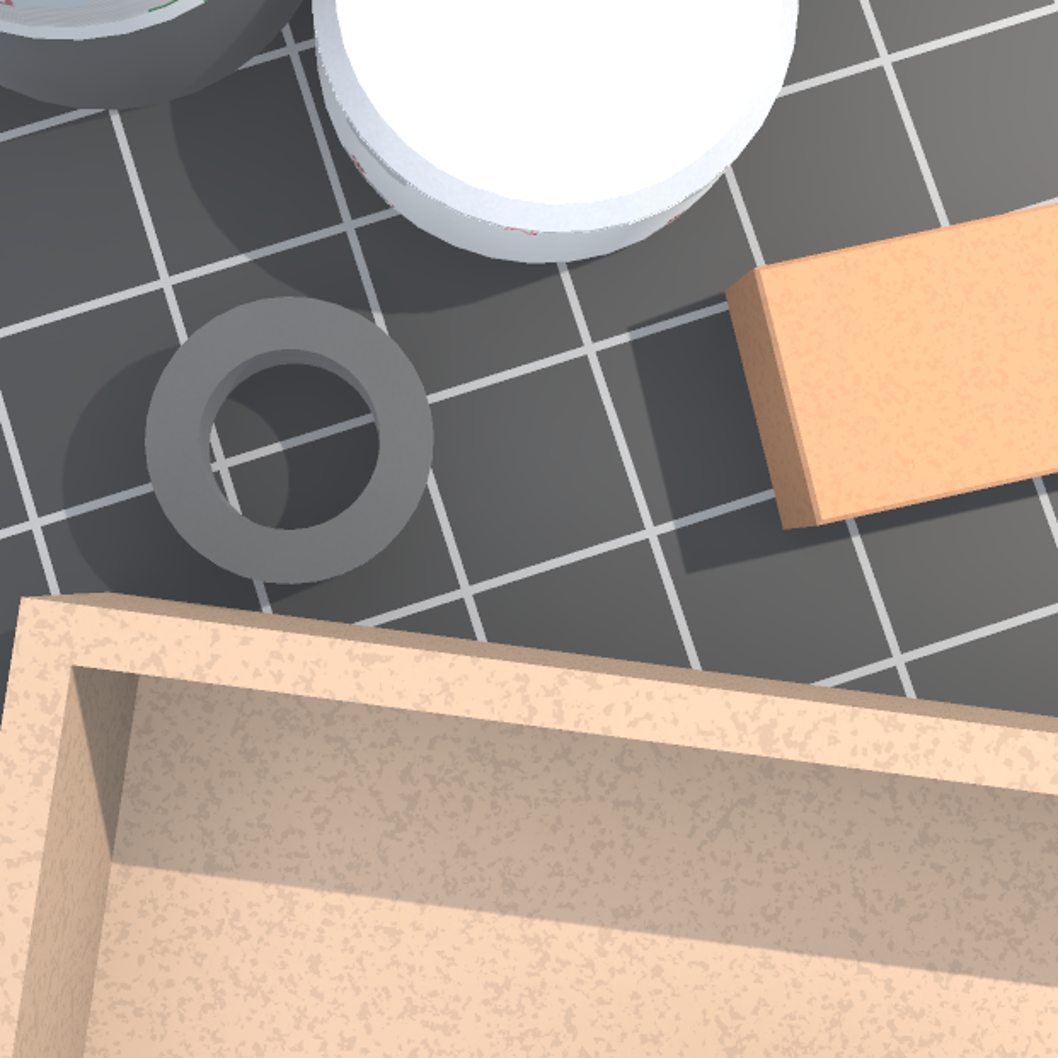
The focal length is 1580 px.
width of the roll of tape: 2 inches
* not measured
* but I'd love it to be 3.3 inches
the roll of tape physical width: 2 inches
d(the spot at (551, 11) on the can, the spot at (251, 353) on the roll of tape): 3.1 inches
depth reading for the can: 10.6 inches
